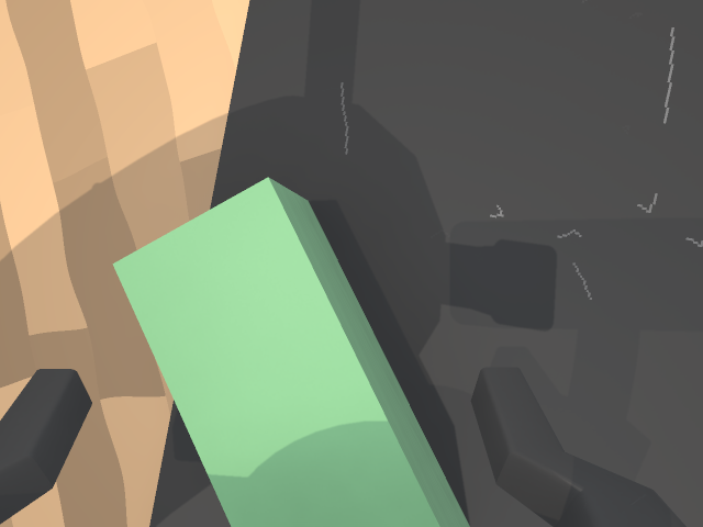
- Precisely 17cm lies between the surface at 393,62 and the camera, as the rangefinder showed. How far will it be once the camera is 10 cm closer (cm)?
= 7
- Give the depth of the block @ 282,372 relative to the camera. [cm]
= 12.6
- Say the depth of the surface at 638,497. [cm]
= 9.6
